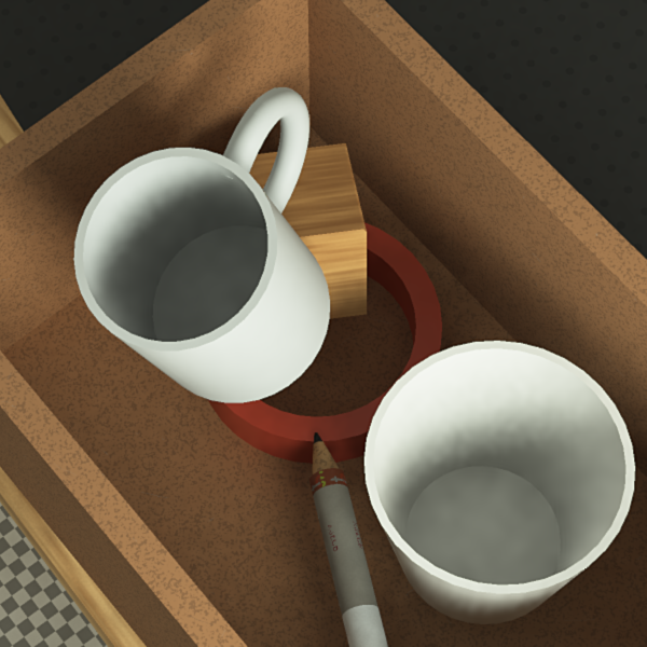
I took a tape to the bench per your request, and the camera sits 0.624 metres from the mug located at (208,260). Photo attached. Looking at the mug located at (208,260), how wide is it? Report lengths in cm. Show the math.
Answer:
Distance from the camera ≈ 62.4 cm, as given
Edges: (74, 265), (300, 240)
Size in pixels = sqrt((300 - 74)^2 + (265 - 240)^2) = 227 px
Focal length ≈ 2070 px
True size = distance from the camera * size in pixels / focal length = 62.4 * 227 / 2070 = 6.8 cm
